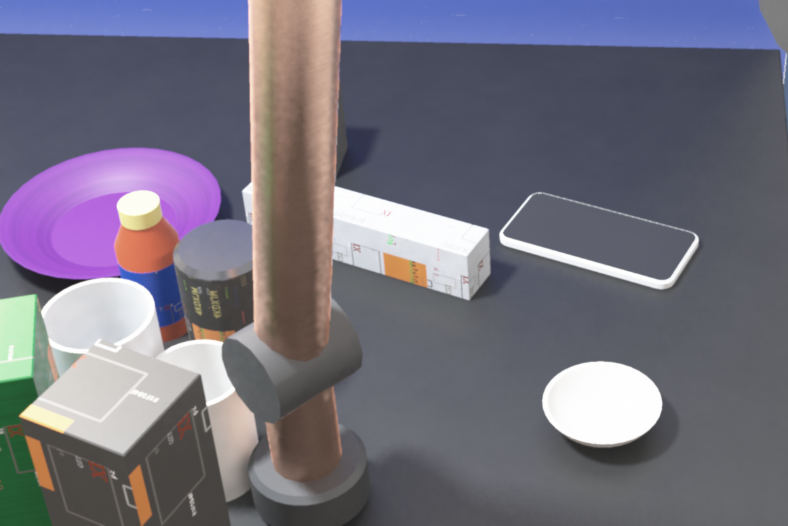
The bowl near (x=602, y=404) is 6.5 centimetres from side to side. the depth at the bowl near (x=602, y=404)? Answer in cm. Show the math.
Physical size = 6.5 cm (from the question)
Opposite edges: (543, 404), (660, 404)
Size in the image = 660 − 543 = 117 px
Focal length ≈ 1500 px
Depth = focal length × physical size / size in the image = 1500 × 6.5 / 117 = 83.3 cm
